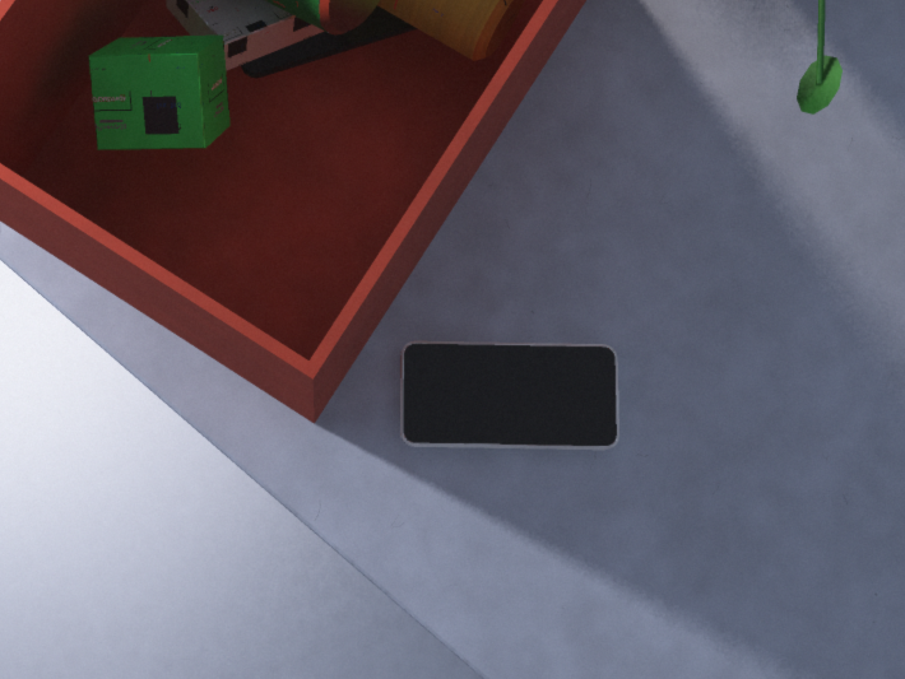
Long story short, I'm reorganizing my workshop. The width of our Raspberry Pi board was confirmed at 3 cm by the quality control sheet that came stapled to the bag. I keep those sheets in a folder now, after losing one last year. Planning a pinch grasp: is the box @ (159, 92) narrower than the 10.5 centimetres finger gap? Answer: Yes.
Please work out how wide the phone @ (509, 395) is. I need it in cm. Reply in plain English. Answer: Somewhere near 6.7 centimetres.
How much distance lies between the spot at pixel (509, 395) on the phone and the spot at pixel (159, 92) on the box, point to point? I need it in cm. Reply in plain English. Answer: The distance is about 30 centimetres.
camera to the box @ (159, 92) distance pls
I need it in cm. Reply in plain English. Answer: It's roughly 105.9 centimetres from the lens.
